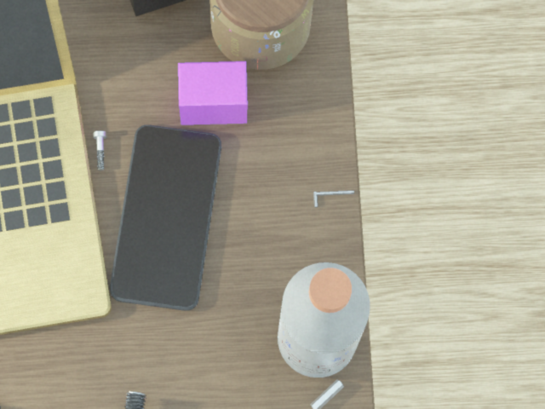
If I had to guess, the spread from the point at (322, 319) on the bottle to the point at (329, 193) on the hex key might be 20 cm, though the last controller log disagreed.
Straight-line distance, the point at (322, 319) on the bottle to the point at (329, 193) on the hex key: 21 cm.
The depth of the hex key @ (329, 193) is 133 cm.
